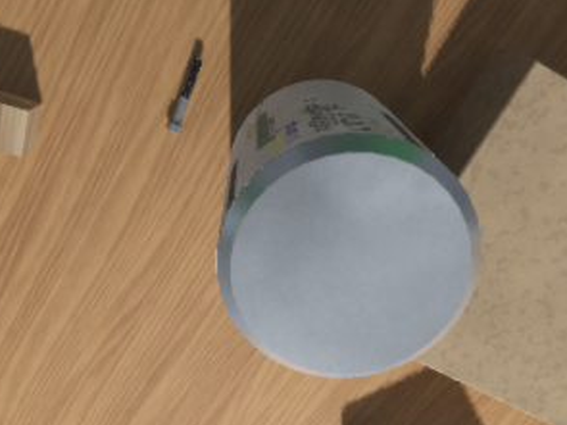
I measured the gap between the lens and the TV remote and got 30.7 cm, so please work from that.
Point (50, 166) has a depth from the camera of 28.1 cm.
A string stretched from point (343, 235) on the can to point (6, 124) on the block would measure 15.1 cm.
